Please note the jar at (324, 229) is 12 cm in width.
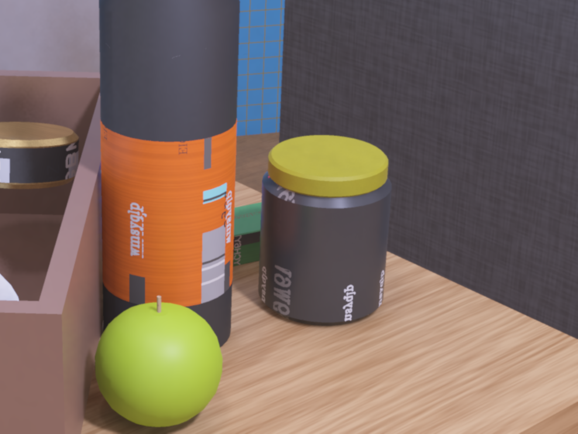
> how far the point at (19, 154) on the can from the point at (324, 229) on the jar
30.1 cm
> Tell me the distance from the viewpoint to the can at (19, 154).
133.9 cm.
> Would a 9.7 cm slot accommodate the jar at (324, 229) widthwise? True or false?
false
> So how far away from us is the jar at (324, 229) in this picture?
The camera is 128.1 cm from the jar at (324, 229).
